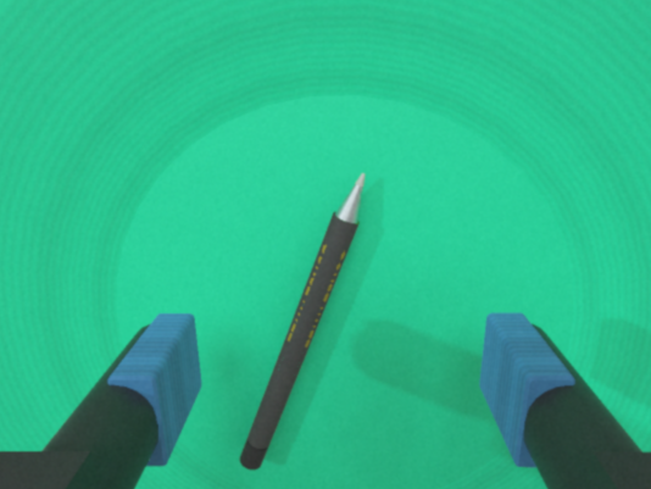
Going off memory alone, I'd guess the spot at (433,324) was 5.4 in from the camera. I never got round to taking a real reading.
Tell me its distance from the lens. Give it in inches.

5.7 in

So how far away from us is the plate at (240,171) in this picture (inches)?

5.3 in

